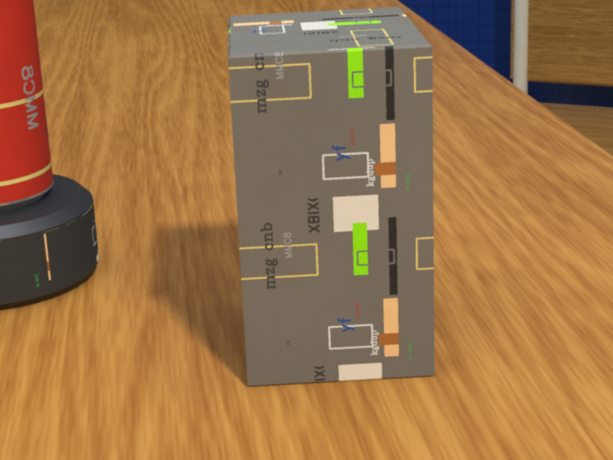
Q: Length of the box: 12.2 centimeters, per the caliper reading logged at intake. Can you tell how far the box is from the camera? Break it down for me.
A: Actual size ≈ 12.2 cm (given)
Opposite edges: (327, 11), (347, 381)
Size in pixels = √((347 − 327)² + (381 − 11)²) = 371 px
Focal length ≈ 1220 px
Depth = focal length × actual size ÷ size in pixels = 1220 × 12.2 ÷ 371 = 40.1 cm
